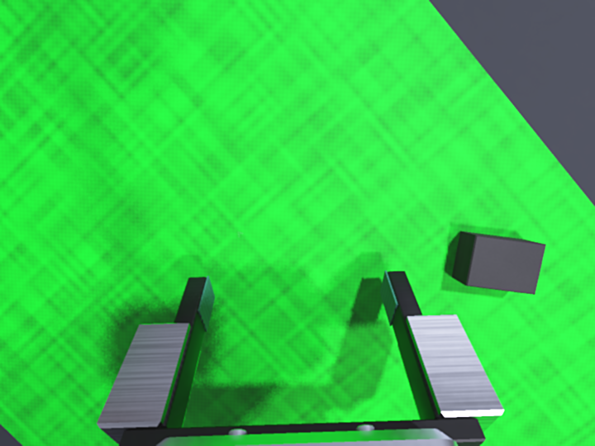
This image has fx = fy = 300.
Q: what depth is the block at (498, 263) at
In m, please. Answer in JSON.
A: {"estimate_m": 0.14}
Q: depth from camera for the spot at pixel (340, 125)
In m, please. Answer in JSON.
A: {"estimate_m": 0.15}
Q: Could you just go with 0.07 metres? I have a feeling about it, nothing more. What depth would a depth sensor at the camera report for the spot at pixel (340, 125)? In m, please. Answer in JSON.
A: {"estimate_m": 0.15}
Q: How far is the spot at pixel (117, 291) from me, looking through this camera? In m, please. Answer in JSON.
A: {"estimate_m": 0.16}
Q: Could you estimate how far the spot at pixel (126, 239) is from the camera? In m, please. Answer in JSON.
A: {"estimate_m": 0.16}
